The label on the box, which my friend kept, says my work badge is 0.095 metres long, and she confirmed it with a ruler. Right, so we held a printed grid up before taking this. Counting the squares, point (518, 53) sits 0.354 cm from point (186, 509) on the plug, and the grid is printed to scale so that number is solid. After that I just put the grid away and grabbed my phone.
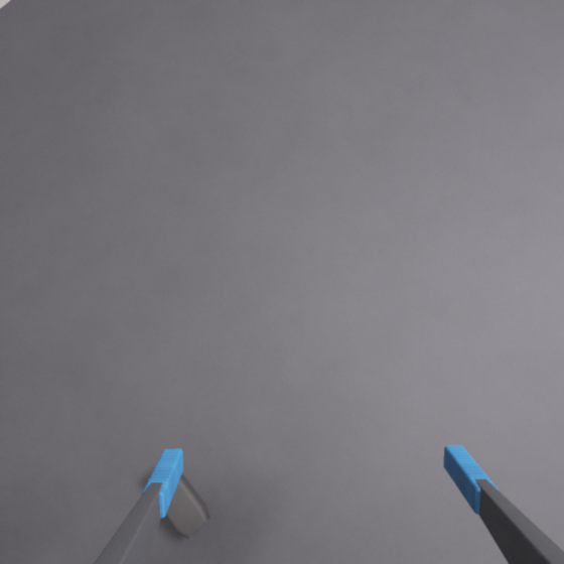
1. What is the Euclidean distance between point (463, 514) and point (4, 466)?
0.234 metres.
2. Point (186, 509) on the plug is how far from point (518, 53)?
That 0.354 cm doesn't fit this picture. I'd estimate 0.354 metres.
